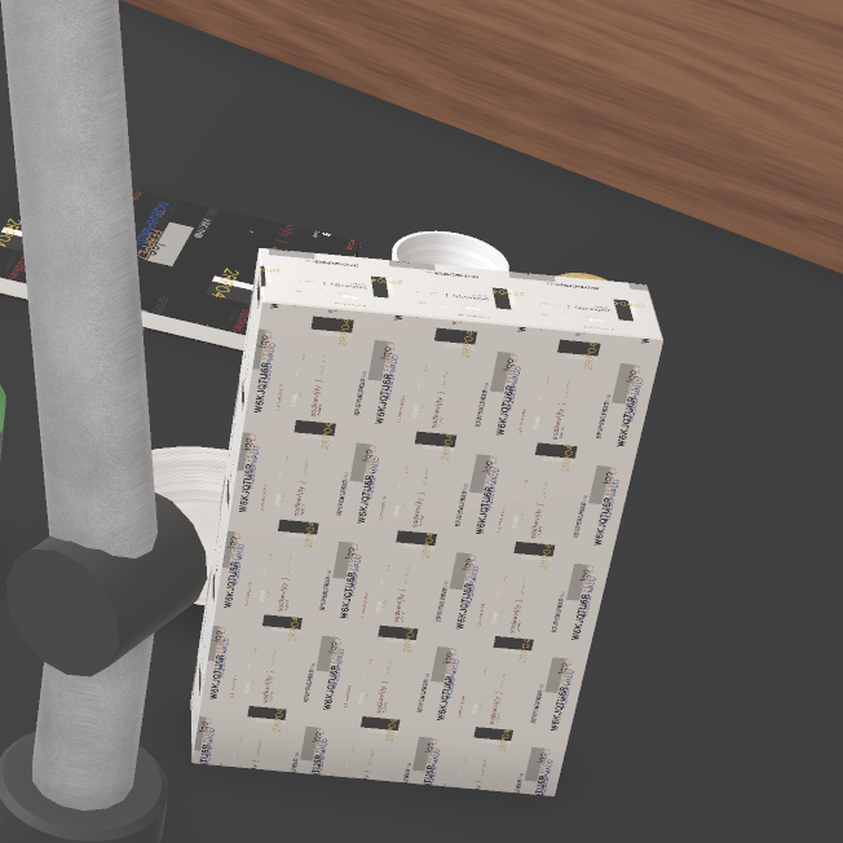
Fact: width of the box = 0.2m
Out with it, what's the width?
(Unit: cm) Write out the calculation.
True size ≈ 20.0 cm (from the question)
No estimate is needed, so the answer is 20.0 cm.
